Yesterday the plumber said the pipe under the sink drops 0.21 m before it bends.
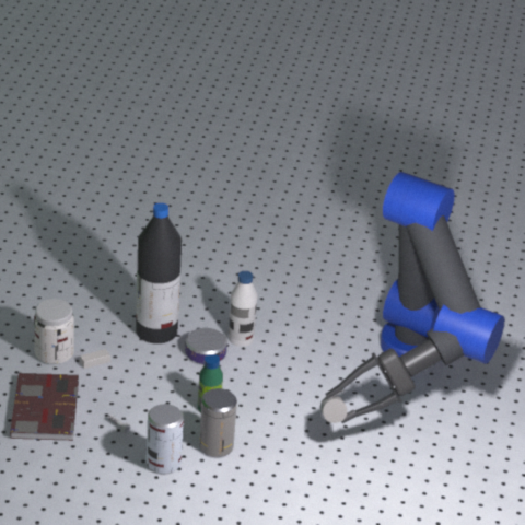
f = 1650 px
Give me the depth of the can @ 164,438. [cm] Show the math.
Real size ≈ 13.2 cm
Edges: (162, 473), (166, 404)
Size in the image = √((166 − 162)² + (473 − 404)²) = 69 px
Distance from the camera = focal length × real size / size in the image = 1650 × 13.2 / 69 = 315.7 cm
